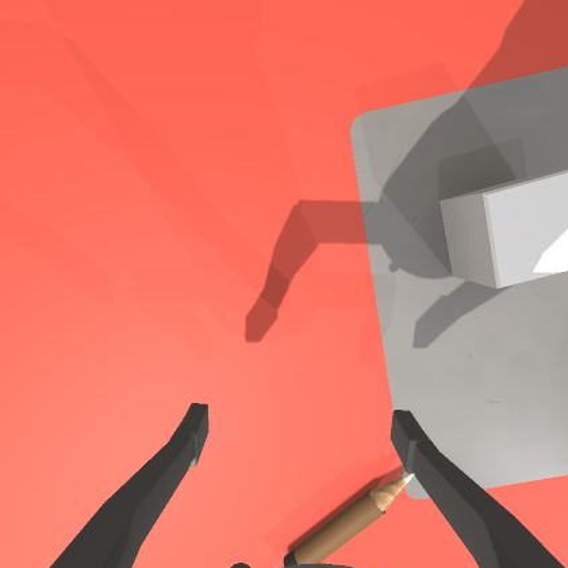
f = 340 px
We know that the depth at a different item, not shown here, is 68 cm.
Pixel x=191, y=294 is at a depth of 20 cm.
